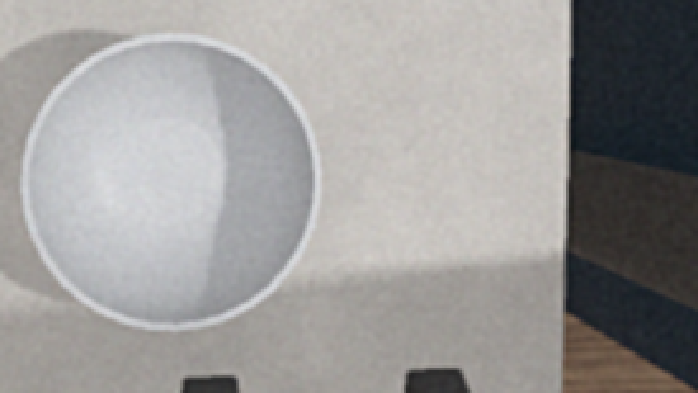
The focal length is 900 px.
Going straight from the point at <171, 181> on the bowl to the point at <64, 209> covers 56 mm.
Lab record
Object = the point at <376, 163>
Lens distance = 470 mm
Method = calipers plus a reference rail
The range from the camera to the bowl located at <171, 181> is 443 mm.
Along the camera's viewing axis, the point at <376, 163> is 470 mm out.
